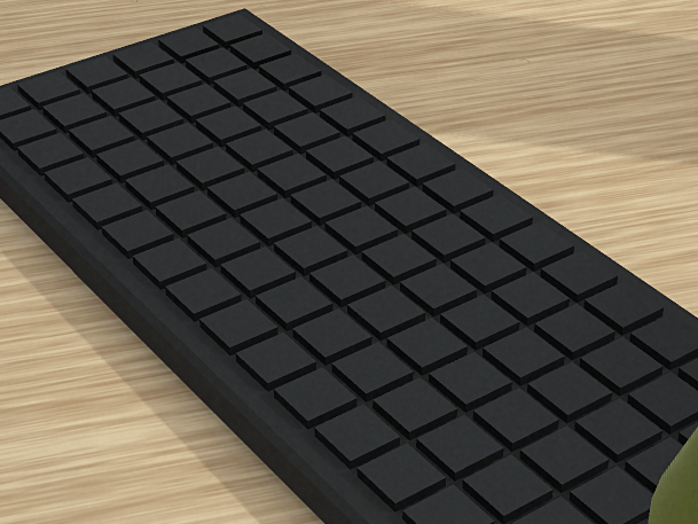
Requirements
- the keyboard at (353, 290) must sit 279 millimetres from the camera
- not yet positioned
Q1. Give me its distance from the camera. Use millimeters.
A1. Estimated at 480 millimetres.

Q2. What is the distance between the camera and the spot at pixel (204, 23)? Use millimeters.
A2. Looks like 622 millimetres.

